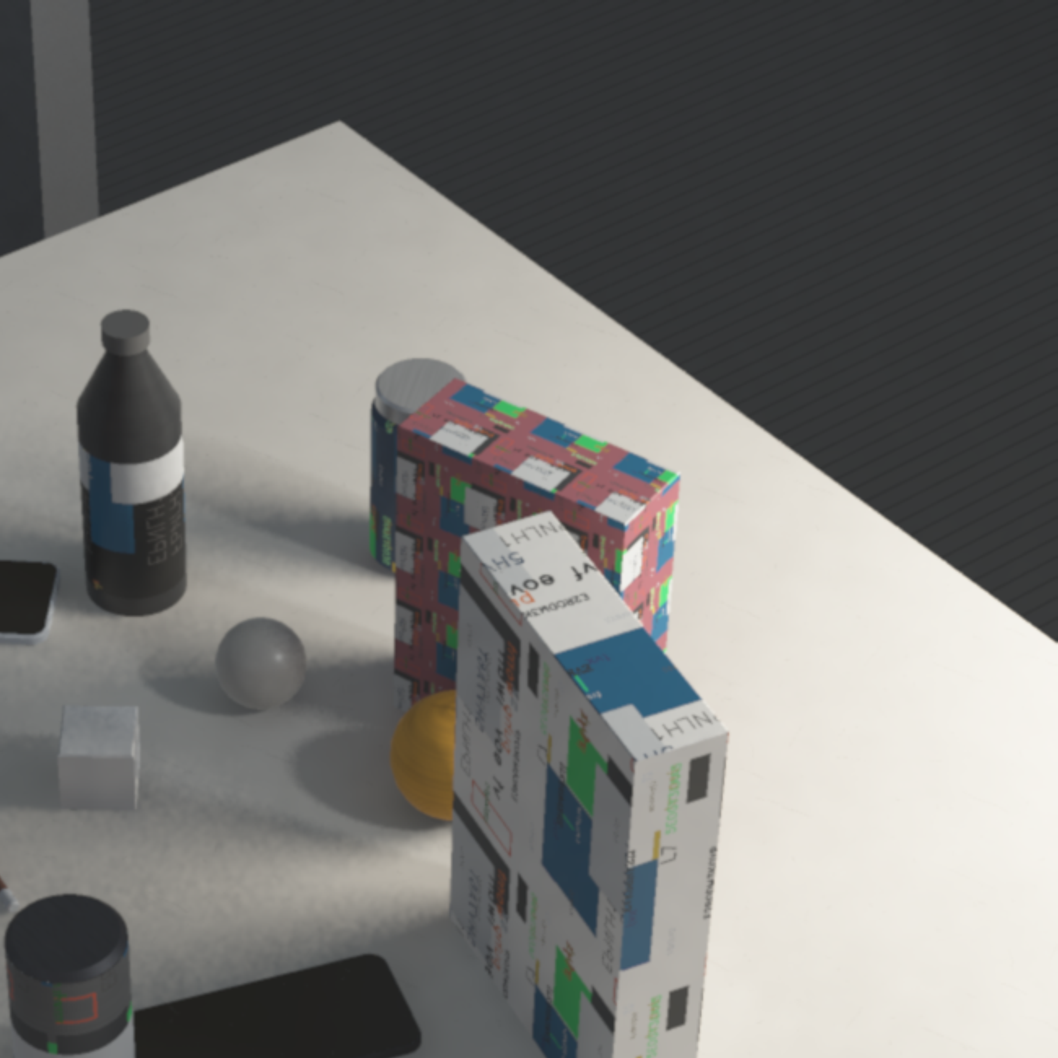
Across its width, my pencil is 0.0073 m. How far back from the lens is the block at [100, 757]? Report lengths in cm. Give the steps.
Physical span ≈ 4.7 cm
Endpoints: (59, 758), (139, 758)
Span in pixels = 139 − 59 = 80 px
Focal length ≈ 3570 px
Depth = focal length × physical span ÷ span in pixels = 3570 × 4.7 ÷ 80 = 209.7 cm
